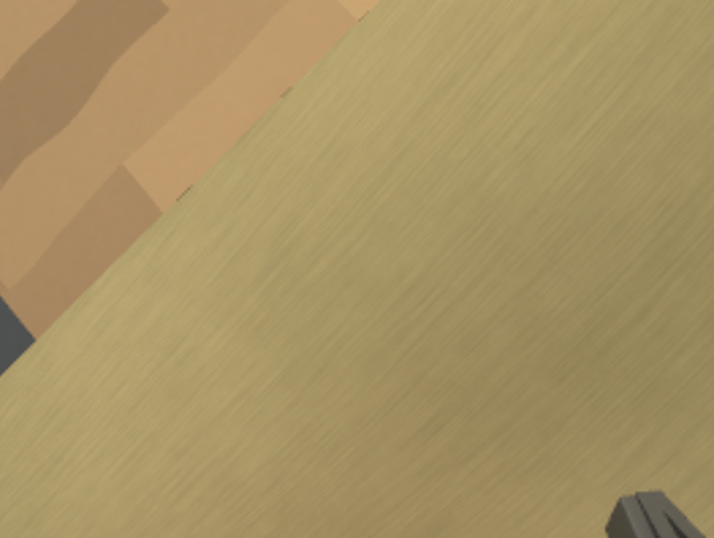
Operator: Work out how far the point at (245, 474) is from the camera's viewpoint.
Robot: 176 mm from the camera.
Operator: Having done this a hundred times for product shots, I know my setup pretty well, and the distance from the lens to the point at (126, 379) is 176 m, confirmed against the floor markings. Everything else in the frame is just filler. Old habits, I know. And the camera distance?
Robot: I think there's been a mix-up: it looks like 176 mm, not 176 m.
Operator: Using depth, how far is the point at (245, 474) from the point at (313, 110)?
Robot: That's roughly 74 mm.
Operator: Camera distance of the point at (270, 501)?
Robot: That's 176 mm.
